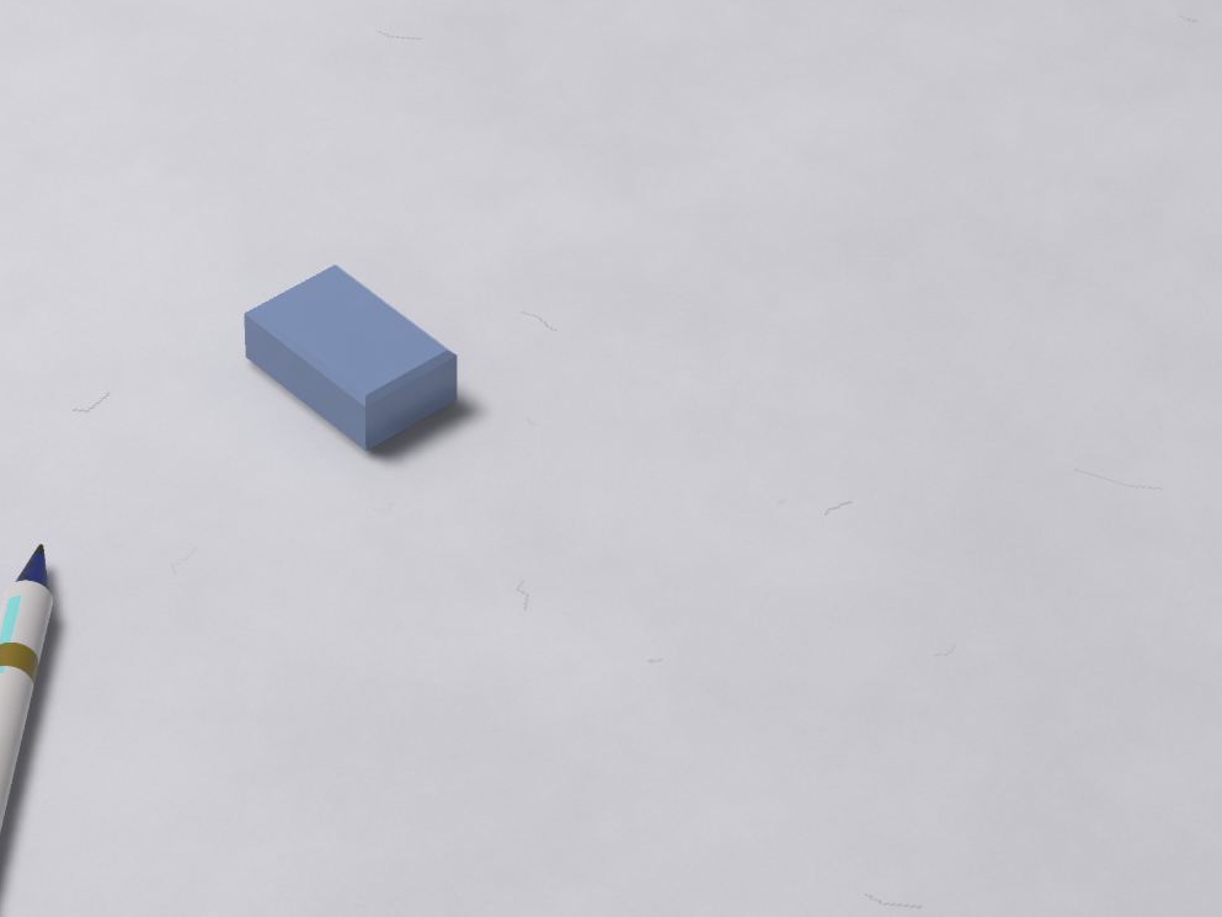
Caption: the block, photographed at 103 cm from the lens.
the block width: 3 cm
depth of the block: 103 cm
